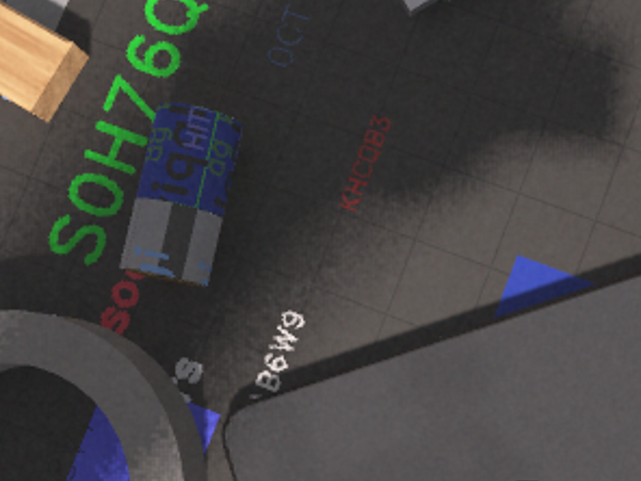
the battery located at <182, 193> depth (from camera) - 25.7 centimetres
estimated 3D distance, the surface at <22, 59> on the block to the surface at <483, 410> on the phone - 17.5 centimetres
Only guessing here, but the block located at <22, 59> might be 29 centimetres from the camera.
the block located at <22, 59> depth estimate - 28.1 centimetres
